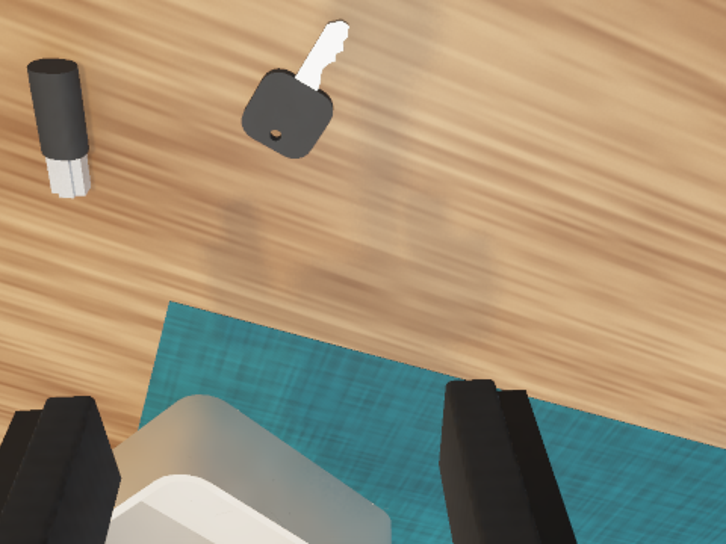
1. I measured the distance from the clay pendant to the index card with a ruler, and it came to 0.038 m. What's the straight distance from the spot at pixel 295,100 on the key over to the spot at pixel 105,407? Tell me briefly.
Roughly 0.177 m in a straight line.
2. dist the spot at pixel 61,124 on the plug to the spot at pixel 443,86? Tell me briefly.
Just about 0.124 m.
